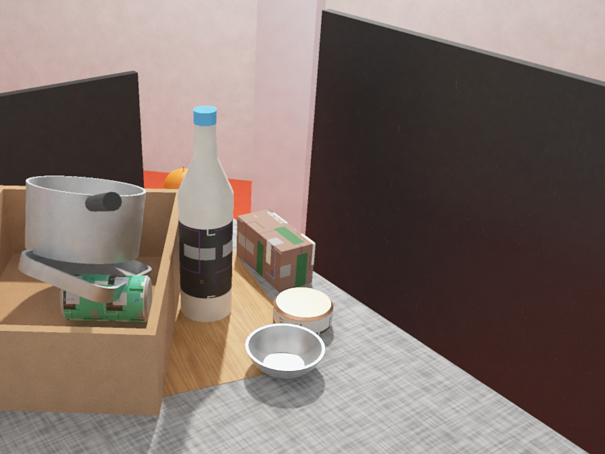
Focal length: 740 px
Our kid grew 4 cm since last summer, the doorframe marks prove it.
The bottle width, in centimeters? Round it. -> 7 cm
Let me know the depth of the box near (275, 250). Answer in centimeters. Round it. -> 112 cm
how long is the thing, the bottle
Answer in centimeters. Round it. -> 31 cm
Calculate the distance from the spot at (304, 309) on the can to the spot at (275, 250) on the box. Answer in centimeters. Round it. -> 13 cm
